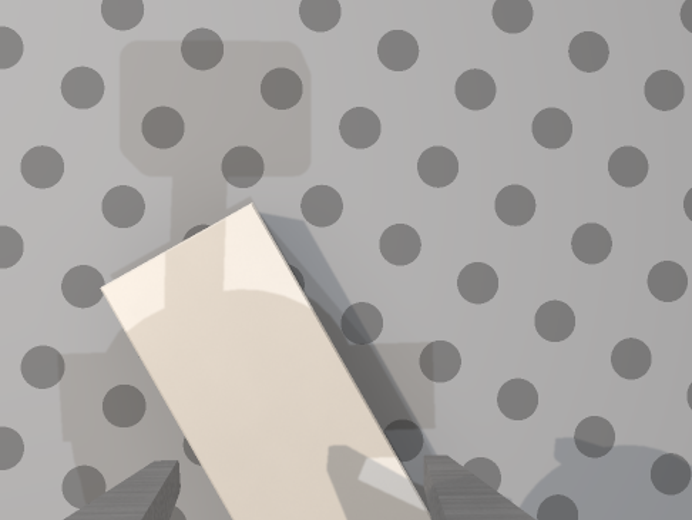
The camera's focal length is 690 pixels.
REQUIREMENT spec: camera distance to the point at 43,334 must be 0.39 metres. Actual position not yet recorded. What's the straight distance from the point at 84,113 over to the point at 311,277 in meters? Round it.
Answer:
0.12 metres.
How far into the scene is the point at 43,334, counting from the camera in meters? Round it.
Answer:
0.28 metres.
